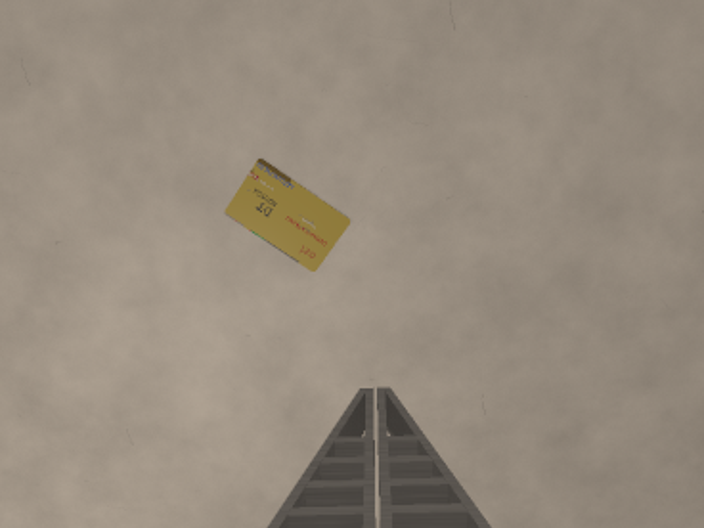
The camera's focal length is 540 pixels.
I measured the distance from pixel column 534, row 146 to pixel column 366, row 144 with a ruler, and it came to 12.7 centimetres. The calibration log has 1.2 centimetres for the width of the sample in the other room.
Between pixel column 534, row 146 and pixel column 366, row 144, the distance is 12.7 centimetres.
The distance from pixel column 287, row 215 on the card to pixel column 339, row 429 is 30.9 centimetres.
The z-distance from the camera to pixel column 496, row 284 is 43.1 centimetres.
